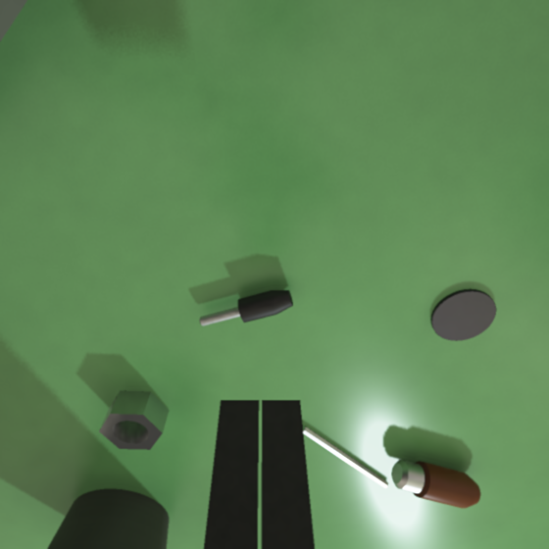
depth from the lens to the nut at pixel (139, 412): 18 centimeters
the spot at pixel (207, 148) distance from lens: 13 centimeters
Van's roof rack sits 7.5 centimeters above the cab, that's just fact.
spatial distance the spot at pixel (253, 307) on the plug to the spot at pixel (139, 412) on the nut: 7.7 centimeters
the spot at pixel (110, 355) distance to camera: 17.8 centimeters
